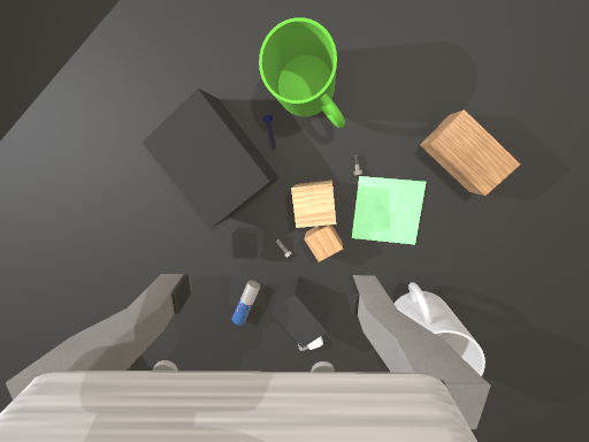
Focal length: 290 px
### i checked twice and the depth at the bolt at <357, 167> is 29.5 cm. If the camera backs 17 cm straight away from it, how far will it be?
46.5 cm.

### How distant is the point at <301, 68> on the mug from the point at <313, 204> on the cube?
13.5 cm.

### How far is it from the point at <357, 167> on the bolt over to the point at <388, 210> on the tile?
5.6 cm.

